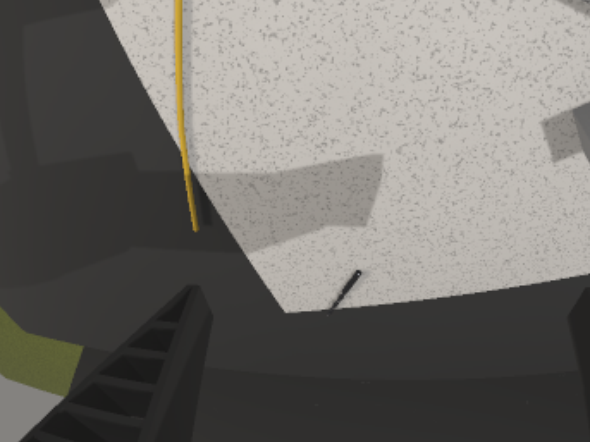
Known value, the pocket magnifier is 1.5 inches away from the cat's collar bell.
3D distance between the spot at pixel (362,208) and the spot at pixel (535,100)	4 inches
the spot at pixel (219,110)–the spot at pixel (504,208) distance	5.9 inches
